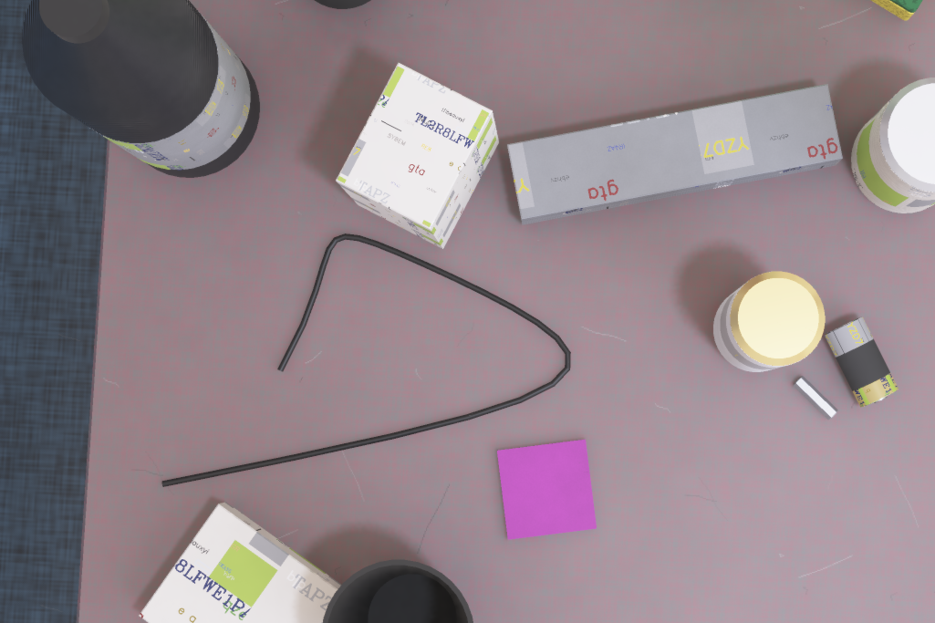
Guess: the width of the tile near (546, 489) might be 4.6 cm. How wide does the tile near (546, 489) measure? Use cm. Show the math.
Depth ~ 124.8 cm
Endpoints: (503, 494), (590, 484)
Span in the image = sqrt((590 - 503)**2 + (494 - 484)**2) = 88 px
Focal length ~ 2020 px
Actual span = depth * span in the image / focal length = 124.8 * 88 / 2020 = 5.4 cm
